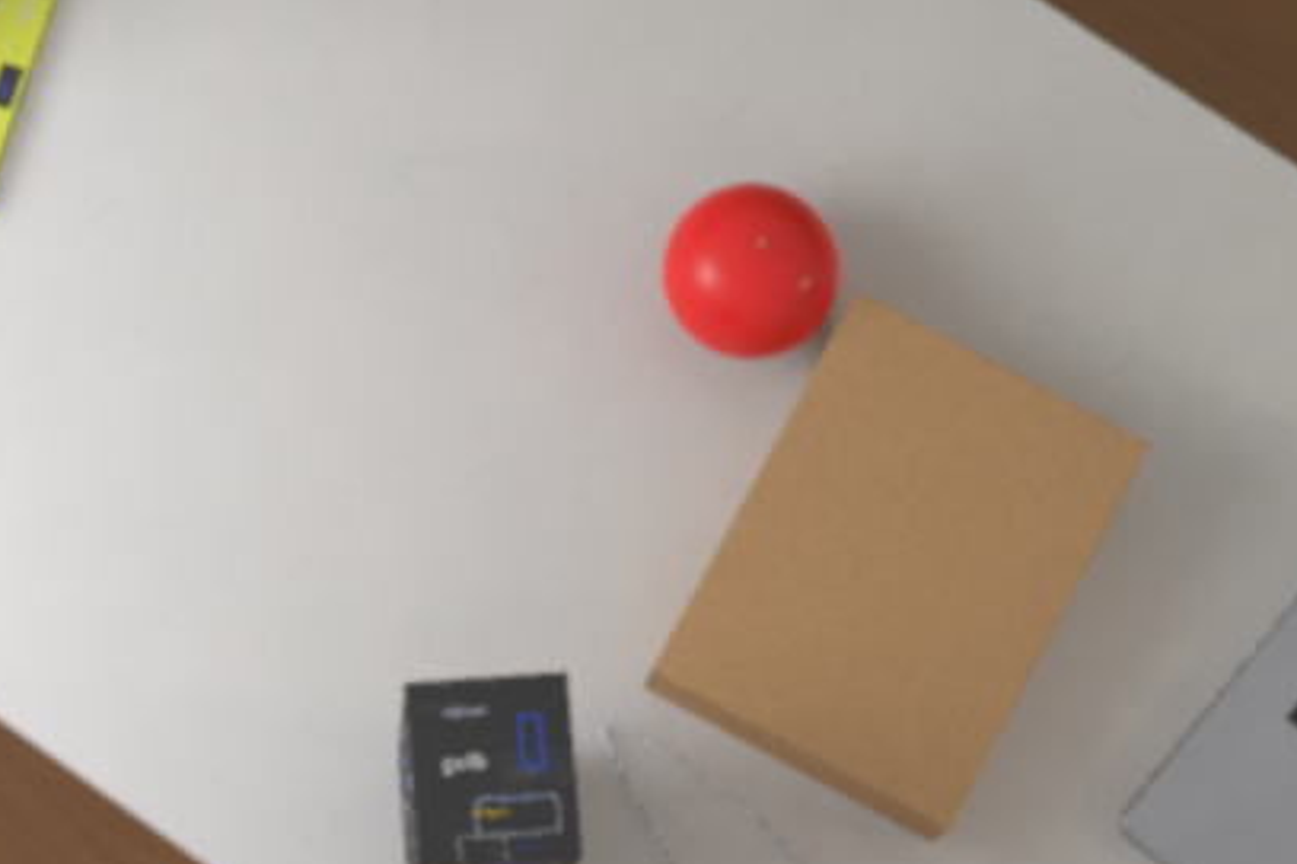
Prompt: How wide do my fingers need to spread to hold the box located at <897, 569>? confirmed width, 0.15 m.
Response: 0.15 m

